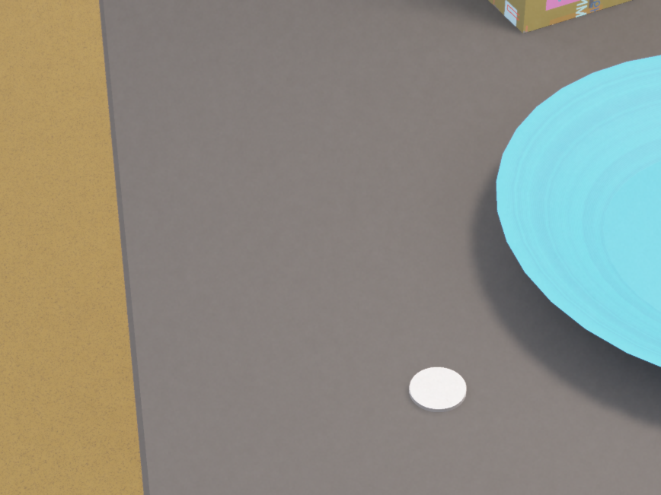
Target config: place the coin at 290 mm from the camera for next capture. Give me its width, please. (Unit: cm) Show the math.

Depth ≈ 49.1 cm
Edges: (410, 389), (466, 389)
Apparent span = 466 - 410 = 56 px
Focal length ≈ 1490 px
True span = depth * apparent span / focal length = 49.1 * 56 / 1490 = 1.8 cm
